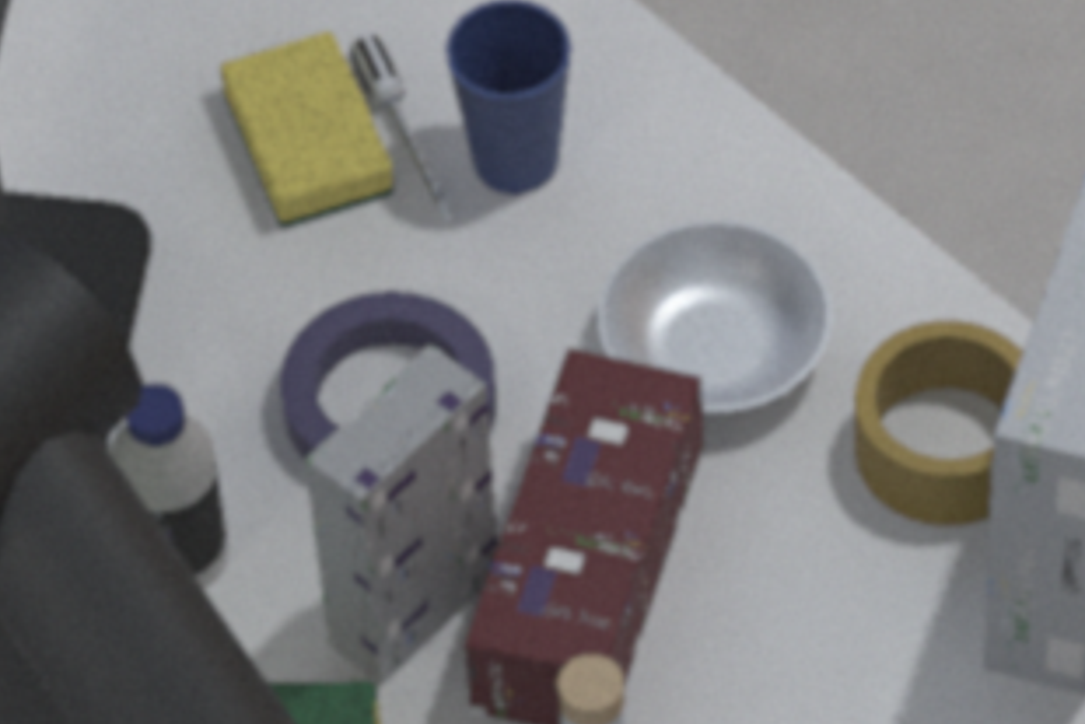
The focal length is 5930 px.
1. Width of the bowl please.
The bowl: about 12 cm.
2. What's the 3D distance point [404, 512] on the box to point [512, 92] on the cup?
roughly 35 cm
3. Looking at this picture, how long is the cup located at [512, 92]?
10 cm.
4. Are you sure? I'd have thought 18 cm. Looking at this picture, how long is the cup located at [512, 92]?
around 10 cm
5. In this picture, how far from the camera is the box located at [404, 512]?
291 cm from the camera.
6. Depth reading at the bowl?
The camera is 312 cm from the bowl.
